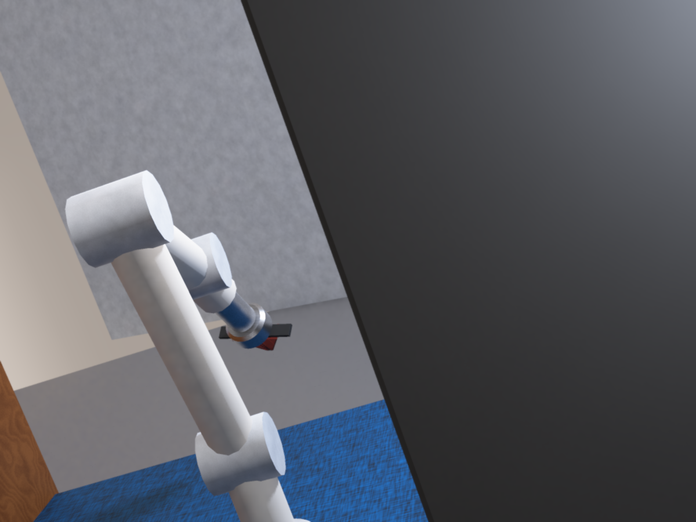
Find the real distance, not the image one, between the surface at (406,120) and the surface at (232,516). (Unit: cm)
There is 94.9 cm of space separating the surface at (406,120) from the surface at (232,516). 94.9
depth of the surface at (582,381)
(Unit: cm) 60.2
